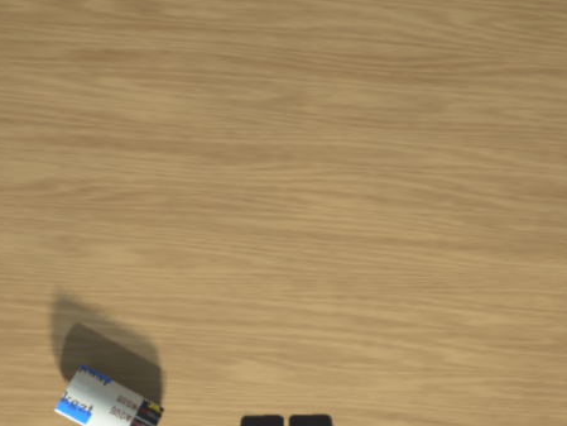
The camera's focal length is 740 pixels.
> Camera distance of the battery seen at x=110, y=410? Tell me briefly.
46.4 cm or so.
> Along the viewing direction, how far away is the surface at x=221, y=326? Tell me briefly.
It's 48.5 cm away.
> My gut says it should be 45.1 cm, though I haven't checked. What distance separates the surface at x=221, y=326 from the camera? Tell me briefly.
The camera is 48.5 cm from the surface at x=221, y=326.
